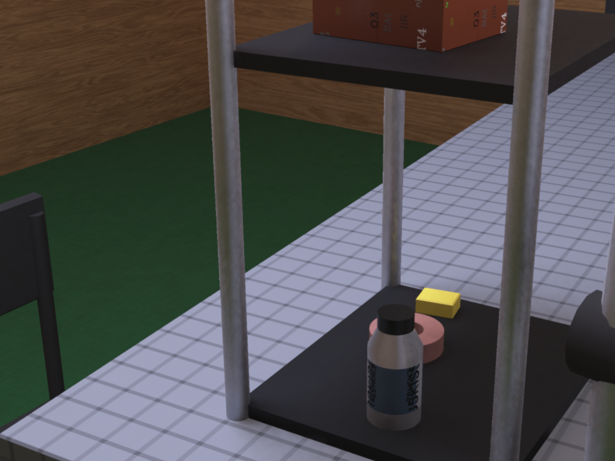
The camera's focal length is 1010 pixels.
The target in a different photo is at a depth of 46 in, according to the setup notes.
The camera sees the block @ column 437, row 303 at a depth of 39 in.
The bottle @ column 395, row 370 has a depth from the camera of 31 in.
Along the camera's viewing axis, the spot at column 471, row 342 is 38 in out.
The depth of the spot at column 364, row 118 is 195 in.
